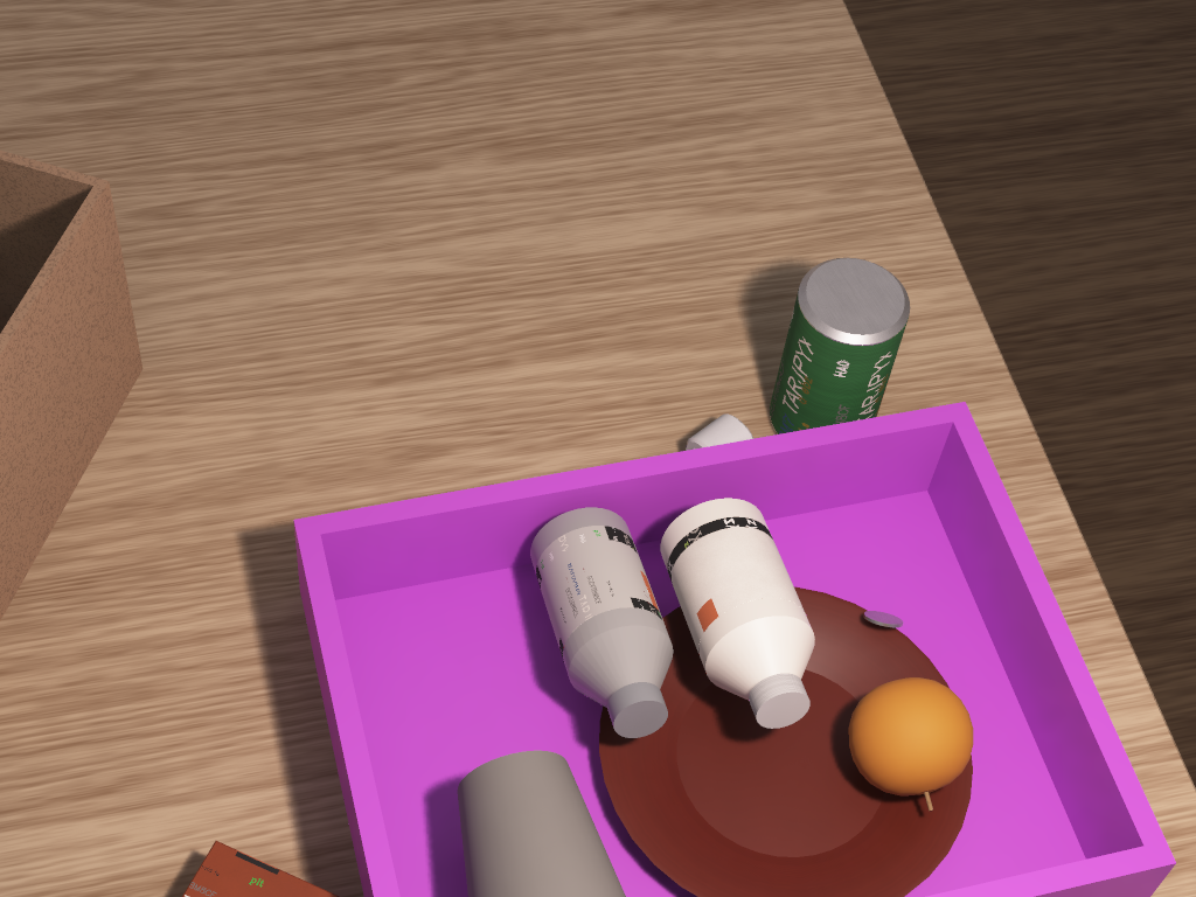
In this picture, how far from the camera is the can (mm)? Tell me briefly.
Estimated at 1137 mm.
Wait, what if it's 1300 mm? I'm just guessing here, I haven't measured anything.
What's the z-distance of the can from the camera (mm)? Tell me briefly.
Roughly 1137 mm.
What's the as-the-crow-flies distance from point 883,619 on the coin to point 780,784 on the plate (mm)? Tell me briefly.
~114 mm
